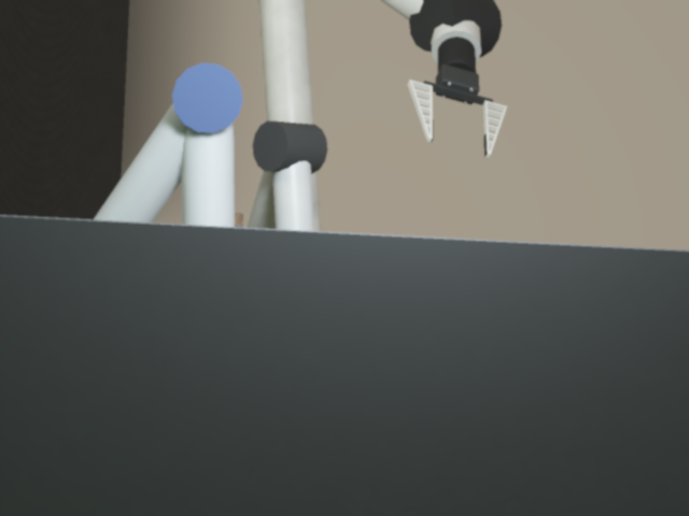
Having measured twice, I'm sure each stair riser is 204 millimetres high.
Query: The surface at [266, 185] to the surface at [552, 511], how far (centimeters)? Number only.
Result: 85.5
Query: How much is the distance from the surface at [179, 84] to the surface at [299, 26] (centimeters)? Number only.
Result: 56.8
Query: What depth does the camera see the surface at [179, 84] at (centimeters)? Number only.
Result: 166
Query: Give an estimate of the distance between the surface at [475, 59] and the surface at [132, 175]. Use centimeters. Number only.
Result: 59.7
